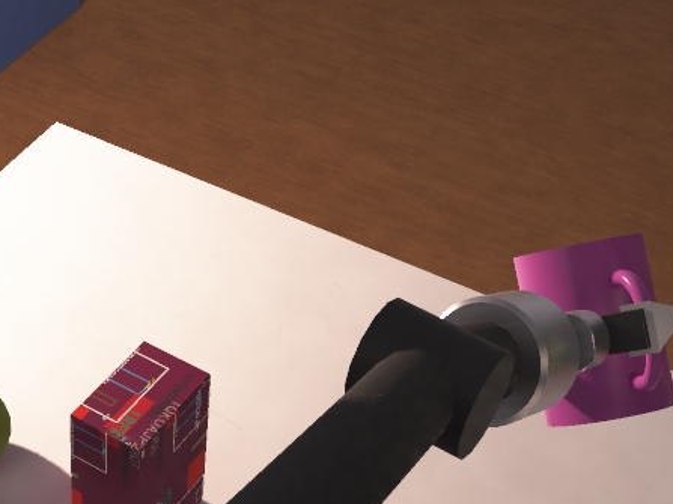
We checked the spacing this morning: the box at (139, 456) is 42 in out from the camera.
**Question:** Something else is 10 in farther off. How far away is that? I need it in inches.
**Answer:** 52 in

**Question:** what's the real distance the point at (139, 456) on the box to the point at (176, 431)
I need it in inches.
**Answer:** 2 in

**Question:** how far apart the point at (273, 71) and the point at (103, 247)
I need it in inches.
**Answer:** 71.1 in

